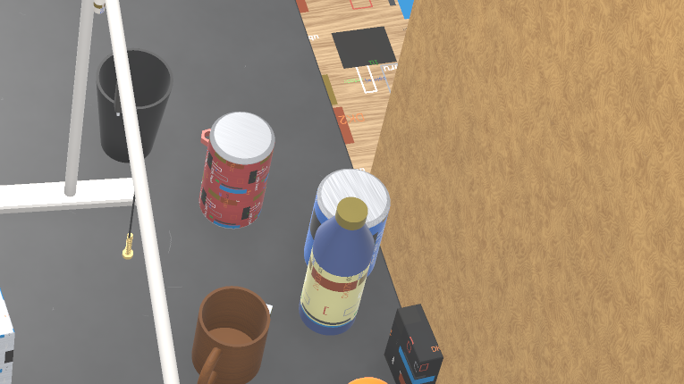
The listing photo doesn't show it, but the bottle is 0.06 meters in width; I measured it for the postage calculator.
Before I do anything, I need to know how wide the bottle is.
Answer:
0.06 meters.
